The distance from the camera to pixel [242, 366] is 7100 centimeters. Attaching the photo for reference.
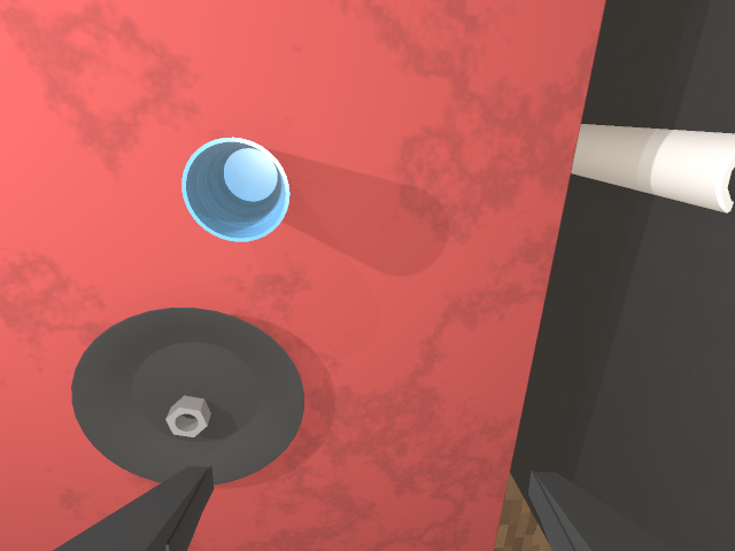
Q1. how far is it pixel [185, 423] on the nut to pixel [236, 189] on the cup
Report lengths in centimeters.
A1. 27.6 centimeters

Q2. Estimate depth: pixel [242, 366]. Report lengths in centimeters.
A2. About 46 centimeters, going by the photo. Is 7100 centimeters a typo?

